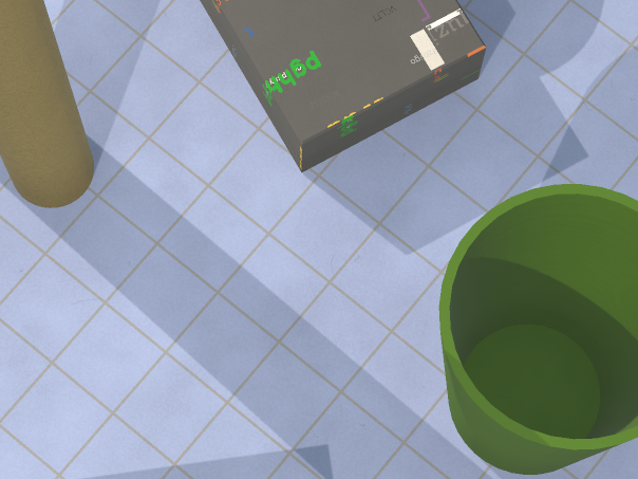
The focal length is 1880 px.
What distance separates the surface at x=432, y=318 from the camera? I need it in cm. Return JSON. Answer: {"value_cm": 64.5}
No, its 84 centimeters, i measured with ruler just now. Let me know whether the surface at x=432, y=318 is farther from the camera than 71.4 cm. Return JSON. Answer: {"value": true}
